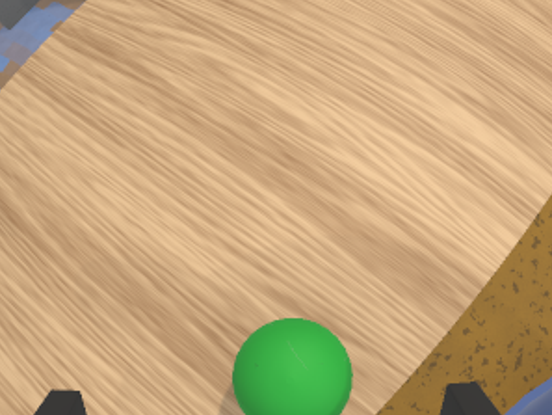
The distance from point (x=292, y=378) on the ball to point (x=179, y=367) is 0.065 m.
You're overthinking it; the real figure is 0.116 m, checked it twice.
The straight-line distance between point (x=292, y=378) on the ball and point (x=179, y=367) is 0.116 m.
